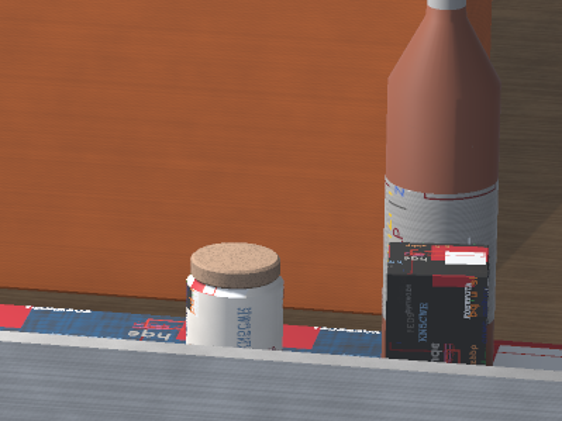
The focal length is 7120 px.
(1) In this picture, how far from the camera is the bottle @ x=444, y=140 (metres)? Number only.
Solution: 5.49
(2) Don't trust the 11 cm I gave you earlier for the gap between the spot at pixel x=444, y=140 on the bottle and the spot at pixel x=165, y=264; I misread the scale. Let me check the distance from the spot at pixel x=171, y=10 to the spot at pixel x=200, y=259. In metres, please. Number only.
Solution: 2.1
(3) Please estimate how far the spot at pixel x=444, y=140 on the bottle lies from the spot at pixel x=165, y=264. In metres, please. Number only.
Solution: 2.11
